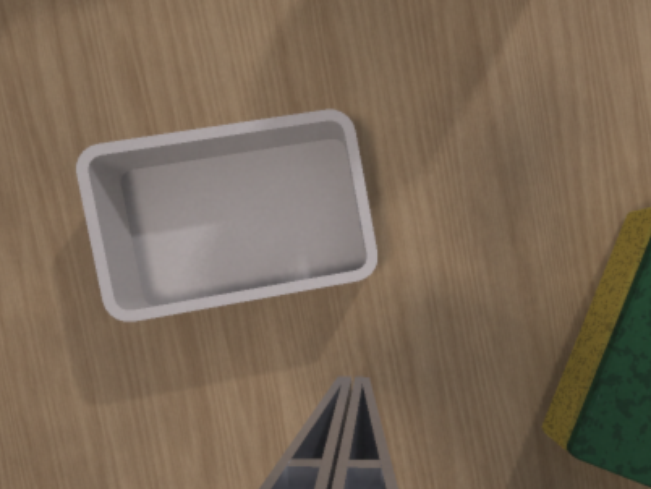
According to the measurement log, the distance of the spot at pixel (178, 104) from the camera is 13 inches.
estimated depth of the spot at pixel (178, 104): 13 inches
